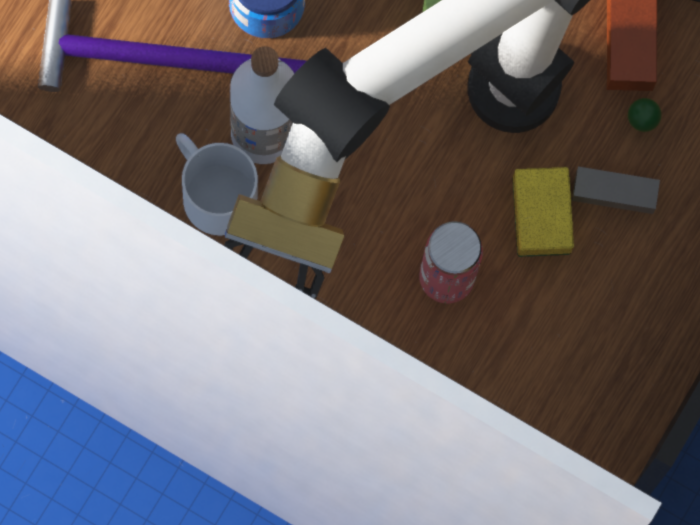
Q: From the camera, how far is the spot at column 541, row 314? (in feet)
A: 12.4 ft
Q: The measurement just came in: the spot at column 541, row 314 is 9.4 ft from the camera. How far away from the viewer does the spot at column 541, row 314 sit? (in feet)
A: 9.4 ft
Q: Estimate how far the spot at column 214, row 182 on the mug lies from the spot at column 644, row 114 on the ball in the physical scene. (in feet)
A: 1.3 ft
